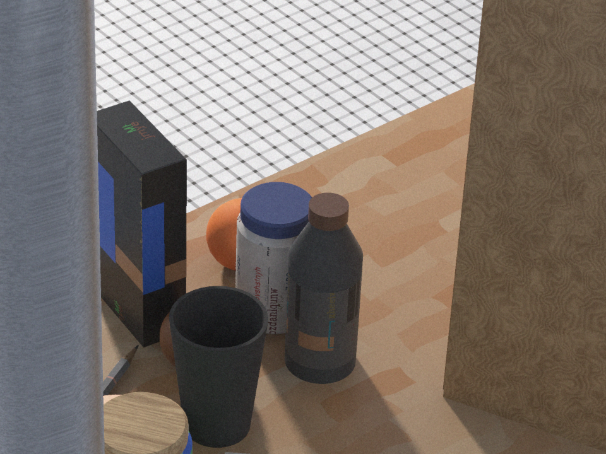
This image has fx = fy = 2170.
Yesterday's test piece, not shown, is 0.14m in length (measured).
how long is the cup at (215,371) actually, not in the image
about 0.12m
